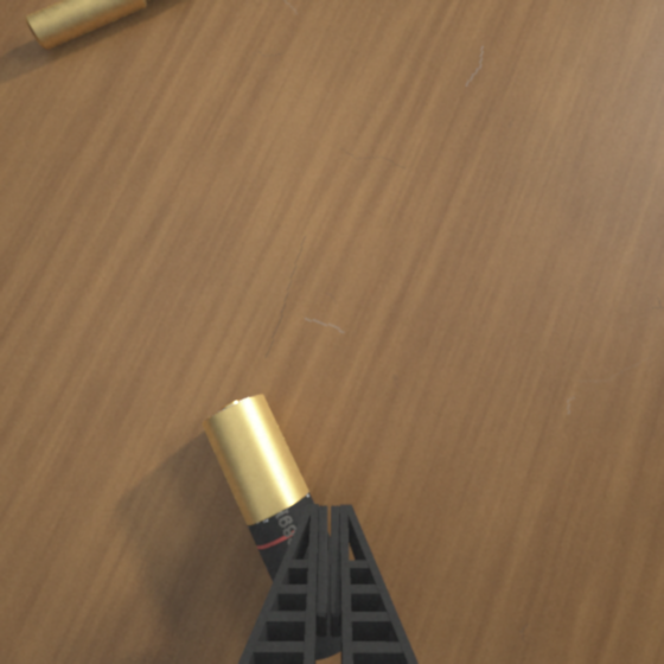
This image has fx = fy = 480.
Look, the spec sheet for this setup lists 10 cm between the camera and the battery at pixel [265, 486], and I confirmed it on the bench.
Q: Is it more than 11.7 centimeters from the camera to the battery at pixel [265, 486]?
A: No.
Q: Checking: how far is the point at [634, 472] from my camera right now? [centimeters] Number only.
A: 11.6
